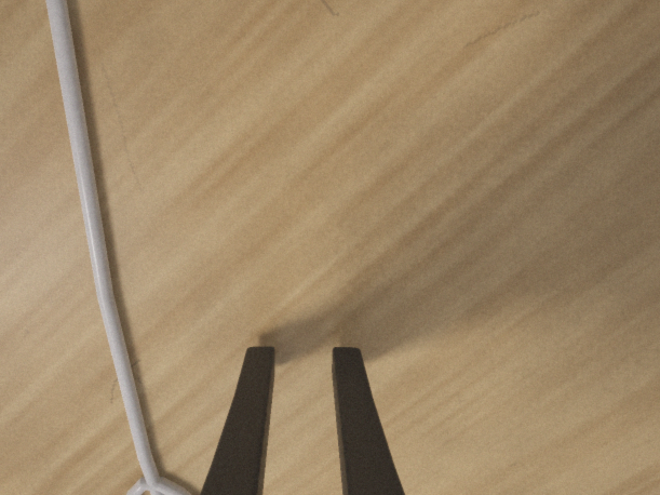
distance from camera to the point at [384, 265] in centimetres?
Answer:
9.5
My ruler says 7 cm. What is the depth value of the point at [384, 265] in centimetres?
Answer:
7
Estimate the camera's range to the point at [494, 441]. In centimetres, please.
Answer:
8.4
